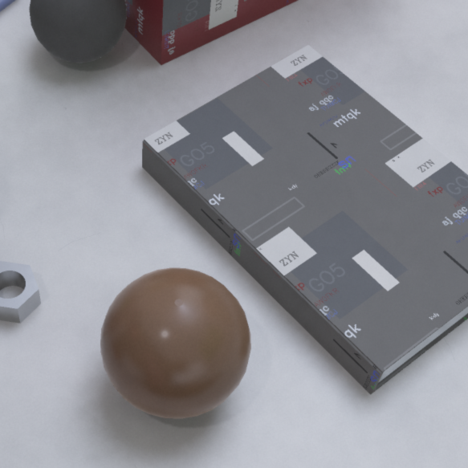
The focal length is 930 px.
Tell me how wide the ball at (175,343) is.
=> Approximately 6.4 cm
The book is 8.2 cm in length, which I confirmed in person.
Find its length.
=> 8.2 cm
